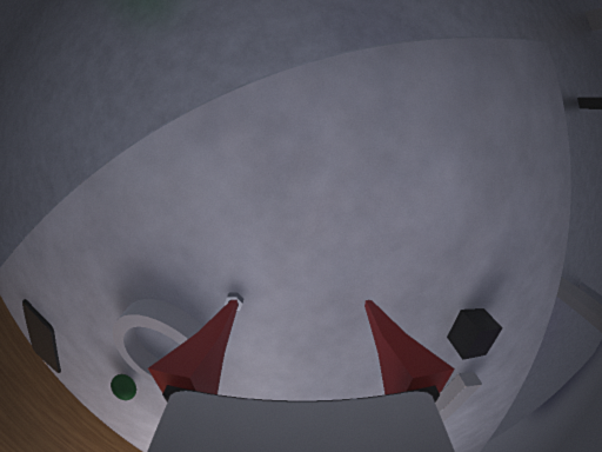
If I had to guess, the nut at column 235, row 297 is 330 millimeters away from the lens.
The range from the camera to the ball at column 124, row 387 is 195 millimeters.
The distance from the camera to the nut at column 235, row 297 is 175 millimeters.
